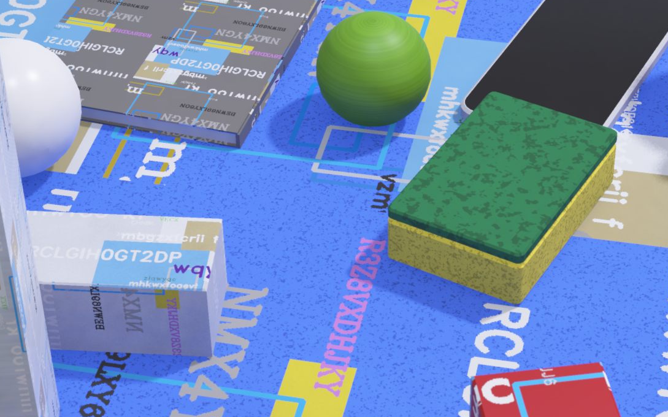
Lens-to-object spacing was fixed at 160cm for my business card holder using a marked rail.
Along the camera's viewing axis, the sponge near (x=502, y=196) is 79.6cm out.
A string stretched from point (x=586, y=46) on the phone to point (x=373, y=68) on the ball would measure 13.6cm.
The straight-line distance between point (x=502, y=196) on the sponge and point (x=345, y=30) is 12.4cm.
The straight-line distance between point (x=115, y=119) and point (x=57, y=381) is 18.1cm.
